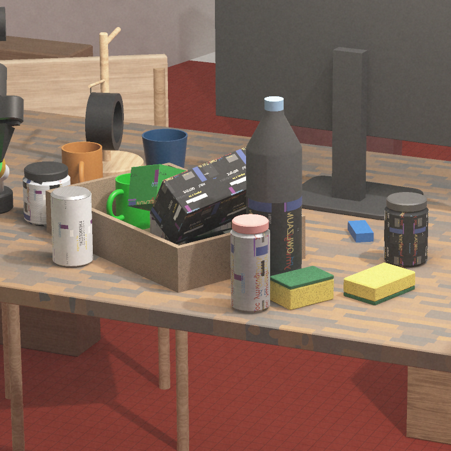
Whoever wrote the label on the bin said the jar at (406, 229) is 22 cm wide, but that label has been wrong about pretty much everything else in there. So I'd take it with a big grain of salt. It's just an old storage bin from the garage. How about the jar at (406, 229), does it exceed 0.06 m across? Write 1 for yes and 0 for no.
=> 1
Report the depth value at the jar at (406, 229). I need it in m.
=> ~3.6 m
